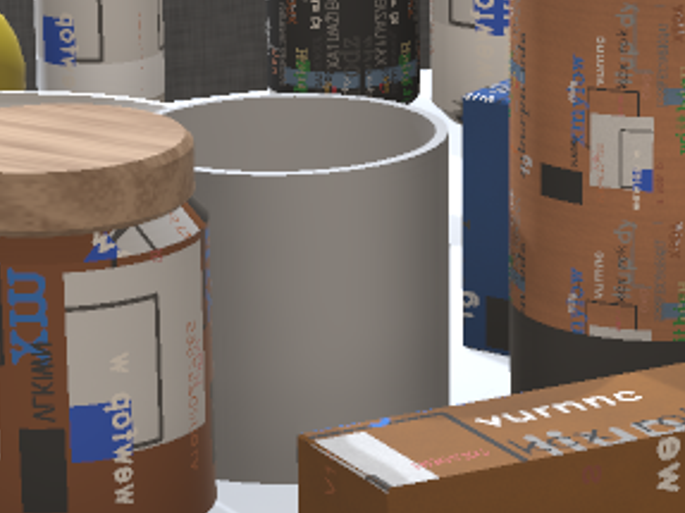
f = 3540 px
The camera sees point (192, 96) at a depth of 4.131 m.
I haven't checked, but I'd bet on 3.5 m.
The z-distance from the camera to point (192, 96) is 4.131 m.
